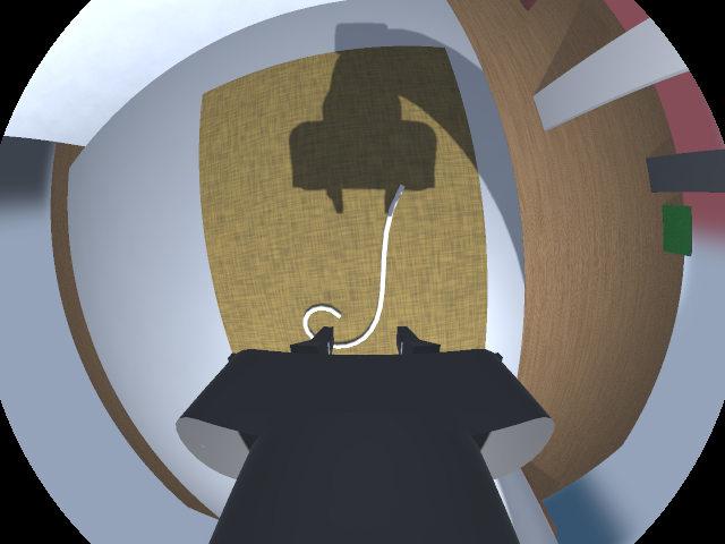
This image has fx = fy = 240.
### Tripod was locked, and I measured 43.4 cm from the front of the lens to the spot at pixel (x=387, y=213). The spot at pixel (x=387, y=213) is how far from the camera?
43.4 cm.

